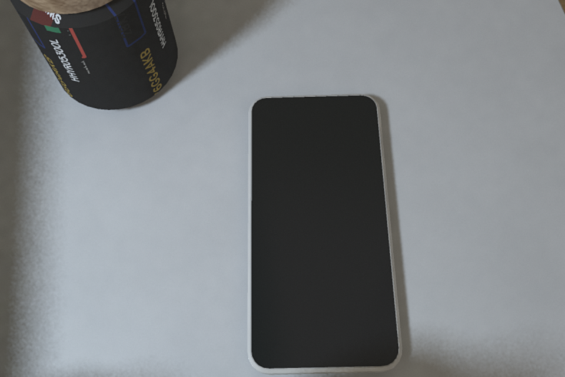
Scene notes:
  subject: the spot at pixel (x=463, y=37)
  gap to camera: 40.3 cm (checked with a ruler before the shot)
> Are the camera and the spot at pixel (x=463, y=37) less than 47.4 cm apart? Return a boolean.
True
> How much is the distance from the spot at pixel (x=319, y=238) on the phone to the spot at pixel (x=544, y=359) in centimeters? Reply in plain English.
The direct distance between the spot at pixel (x=319, y=238) on the phone and the spot at pixel (x=544, y=359) works out to 12.7 cm.
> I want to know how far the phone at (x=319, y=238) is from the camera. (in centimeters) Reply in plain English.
Measured from the camera, the phone at (x=319, y=238) is 34.2 cm away.
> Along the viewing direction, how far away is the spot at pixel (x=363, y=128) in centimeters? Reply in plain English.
Relative to the camera, the spot at pixel (x=363, y=128) sits at a depth of 36.8 cm.
